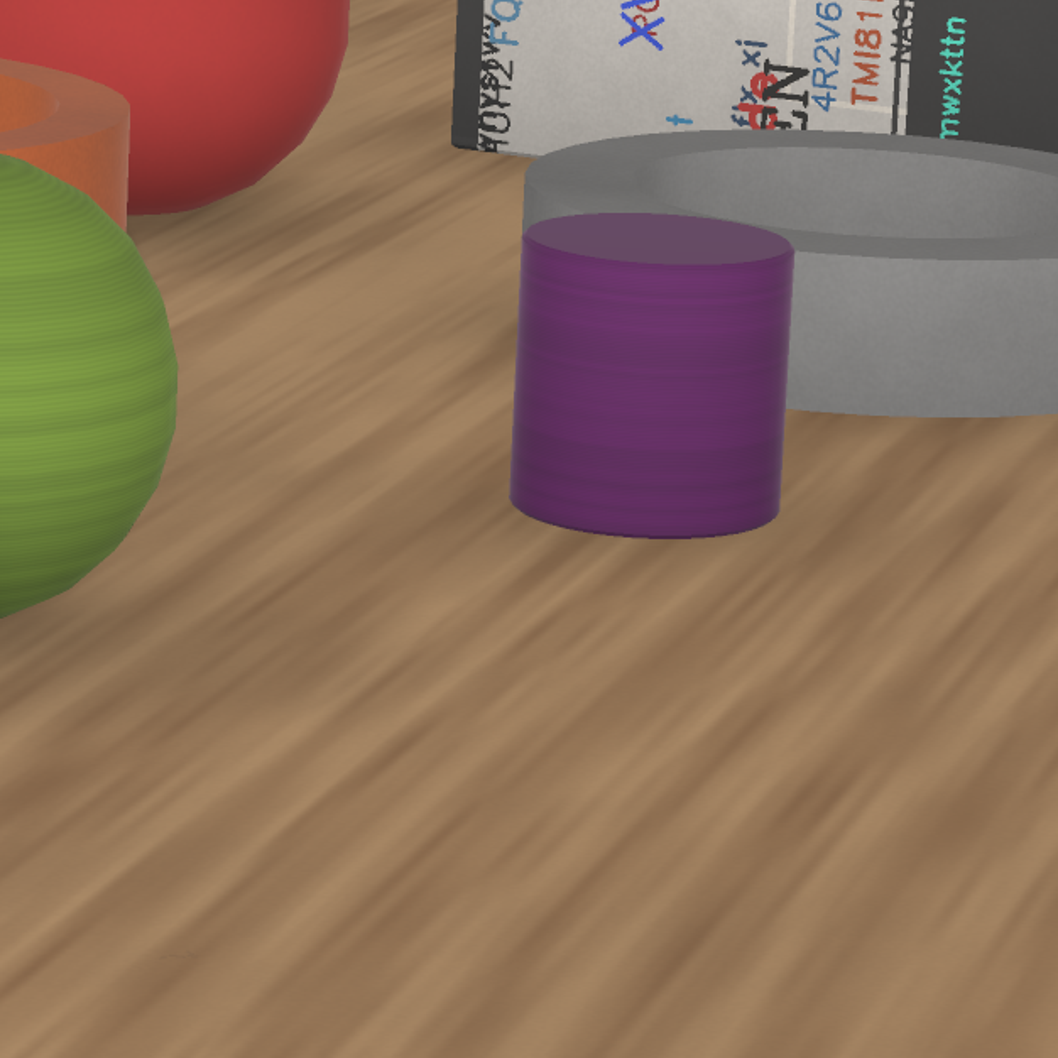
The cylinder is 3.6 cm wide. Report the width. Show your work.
True span ≈ 3.6 cm (from the question)
No estimate is needed, so the answer is 3.6 cm.
